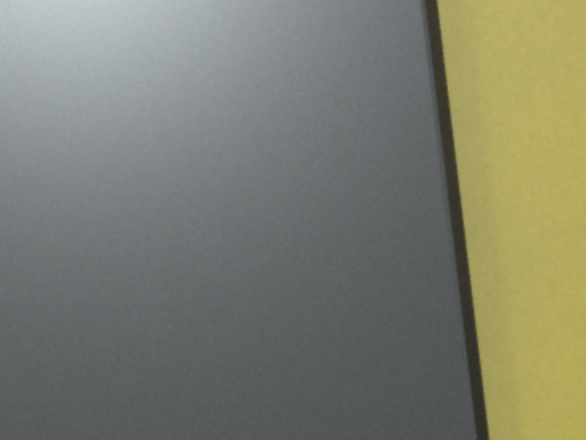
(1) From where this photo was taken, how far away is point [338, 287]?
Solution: around 32.7 cm
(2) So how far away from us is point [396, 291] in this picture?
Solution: around 32.7 cm
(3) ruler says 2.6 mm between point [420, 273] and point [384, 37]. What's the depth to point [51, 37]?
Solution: around 33.2 cm
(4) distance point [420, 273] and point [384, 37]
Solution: 2.6 mm can't be right. It looks like about 2.6 cm.
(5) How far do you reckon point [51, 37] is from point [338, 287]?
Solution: around 4 cm
